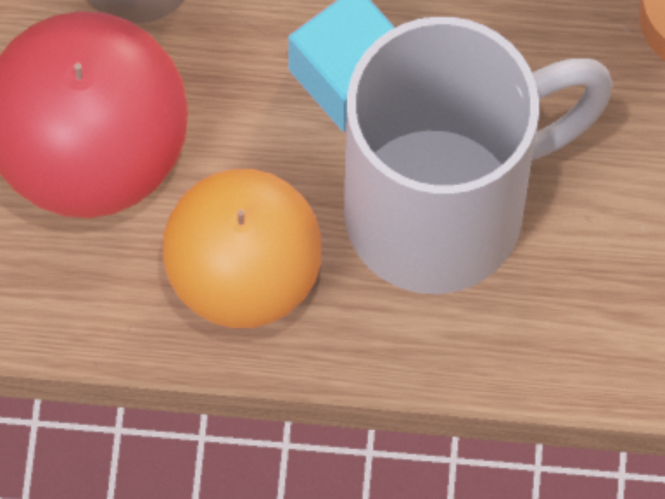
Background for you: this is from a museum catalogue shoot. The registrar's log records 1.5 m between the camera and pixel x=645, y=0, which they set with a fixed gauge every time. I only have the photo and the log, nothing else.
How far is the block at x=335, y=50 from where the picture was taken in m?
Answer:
1.47 m.
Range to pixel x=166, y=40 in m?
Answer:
1.51 m.
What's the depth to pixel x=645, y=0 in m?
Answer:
1.5 m.
